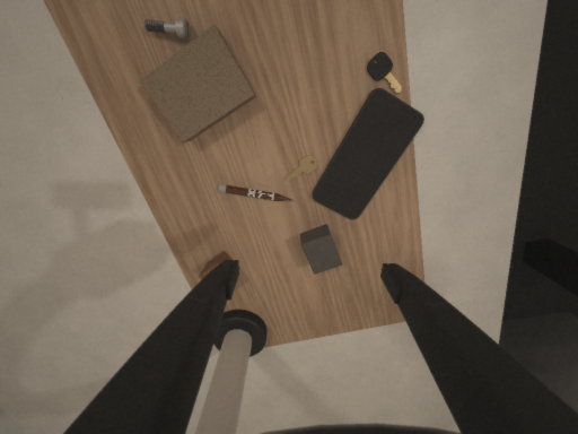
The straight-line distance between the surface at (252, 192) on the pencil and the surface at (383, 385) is 0.44 metres.
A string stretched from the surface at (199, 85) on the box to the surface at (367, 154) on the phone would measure 0.2 metres.
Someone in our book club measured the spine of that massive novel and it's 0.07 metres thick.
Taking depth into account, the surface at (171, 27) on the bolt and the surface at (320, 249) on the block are 0.29 metres apart.
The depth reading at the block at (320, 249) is 0.32 metres.
